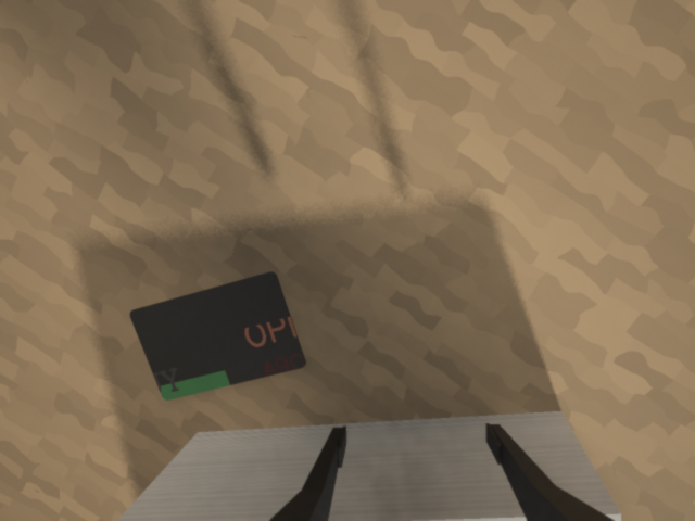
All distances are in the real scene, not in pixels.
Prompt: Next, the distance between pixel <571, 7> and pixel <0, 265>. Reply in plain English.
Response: approx 31.5 centimeters

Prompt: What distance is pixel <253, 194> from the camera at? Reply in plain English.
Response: Looks like 22 centimeters.

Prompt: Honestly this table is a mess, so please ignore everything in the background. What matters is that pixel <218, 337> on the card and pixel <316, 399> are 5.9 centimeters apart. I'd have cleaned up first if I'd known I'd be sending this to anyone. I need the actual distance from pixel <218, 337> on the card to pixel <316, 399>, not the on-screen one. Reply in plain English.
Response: It's 5.9 centimeters.

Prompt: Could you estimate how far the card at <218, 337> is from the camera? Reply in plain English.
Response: The depth is 22.5 centimeters.

